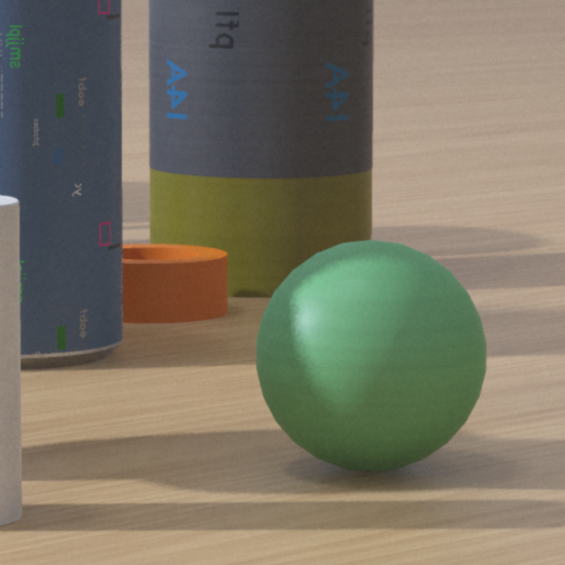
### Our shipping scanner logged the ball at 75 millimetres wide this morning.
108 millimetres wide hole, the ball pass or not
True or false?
True.

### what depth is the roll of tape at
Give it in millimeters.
1482 millimetres.

